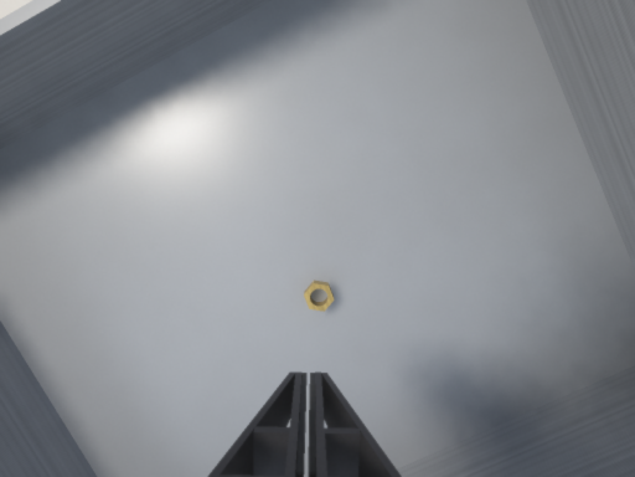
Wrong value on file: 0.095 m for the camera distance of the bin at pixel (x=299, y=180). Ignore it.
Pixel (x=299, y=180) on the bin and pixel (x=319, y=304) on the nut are 0.061 m apart.
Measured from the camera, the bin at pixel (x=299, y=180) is 0.184 m away.
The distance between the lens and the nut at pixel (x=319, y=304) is 0.187 m.
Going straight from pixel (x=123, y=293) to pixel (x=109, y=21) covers 0.121 m.
